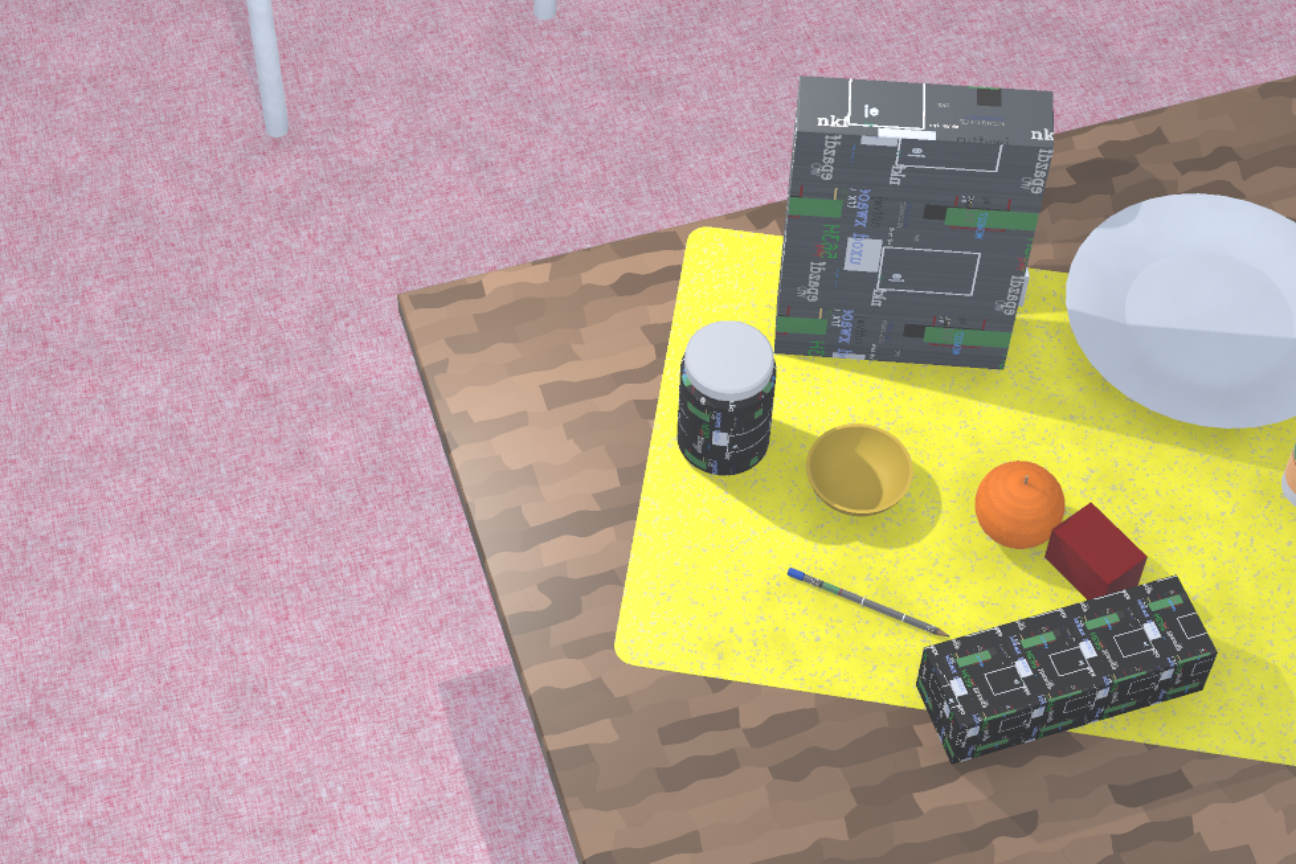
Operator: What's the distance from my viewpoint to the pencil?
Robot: about 7 ft
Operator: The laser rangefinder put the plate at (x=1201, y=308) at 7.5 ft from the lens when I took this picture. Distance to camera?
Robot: 7.5 ft
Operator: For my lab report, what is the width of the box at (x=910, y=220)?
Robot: about 0.6 ft
